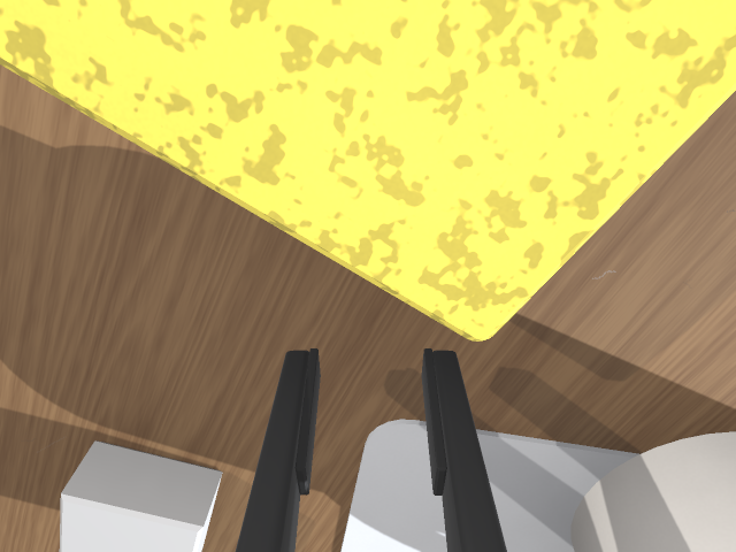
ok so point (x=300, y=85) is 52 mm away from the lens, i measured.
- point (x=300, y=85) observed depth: 52 mm.
